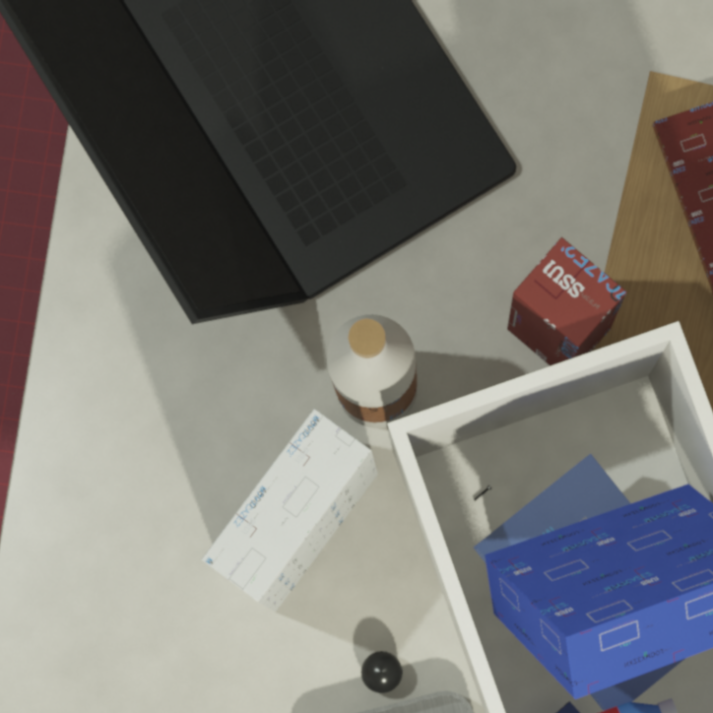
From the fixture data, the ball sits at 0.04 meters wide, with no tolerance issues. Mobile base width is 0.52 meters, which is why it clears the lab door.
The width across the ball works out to 0.04 meters.
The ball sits 2.3 meters from the camera.
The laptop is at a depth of 2.4 meters.
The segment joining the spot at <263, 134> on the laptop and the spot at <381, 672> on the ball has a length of 0.55 meters.
